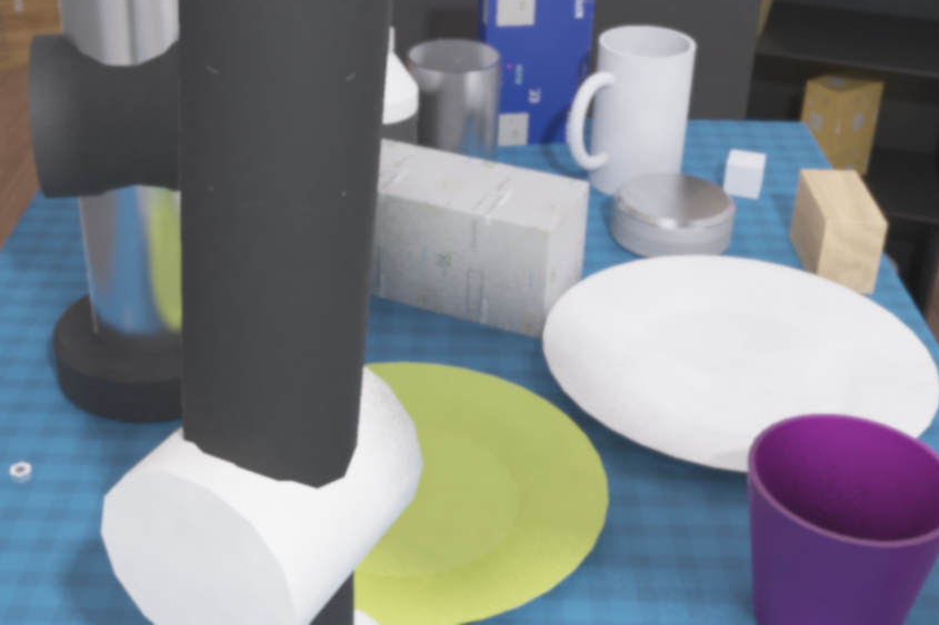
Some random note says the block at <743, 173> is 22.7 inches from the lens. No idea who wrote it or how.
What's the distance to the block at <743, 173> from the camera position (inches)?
38.8
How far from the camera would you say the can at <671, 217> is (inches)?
34.9
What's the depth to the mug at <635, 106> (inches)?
37.5
